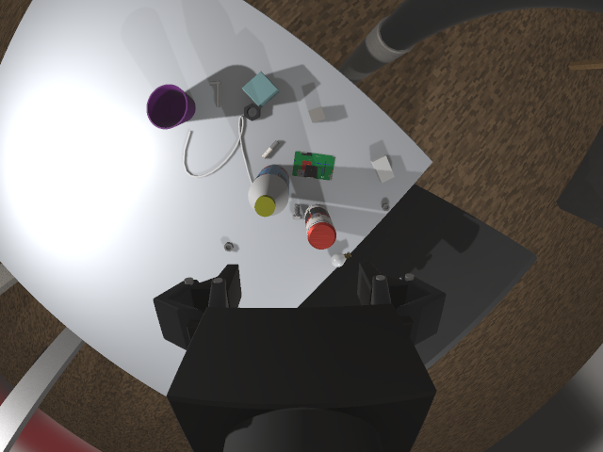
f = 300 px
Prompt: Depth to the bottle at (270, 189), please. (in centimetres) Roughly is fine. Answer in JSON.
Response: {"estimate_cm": 45}

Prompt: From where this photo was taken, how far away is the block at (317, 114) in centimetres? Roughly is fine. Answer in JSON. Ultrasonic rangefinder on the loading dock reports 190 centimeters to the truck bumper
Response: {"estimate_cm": 56}

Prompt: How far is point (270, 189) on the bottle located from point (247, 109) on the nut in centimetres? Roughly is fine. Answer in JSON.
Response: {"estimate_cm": 22}

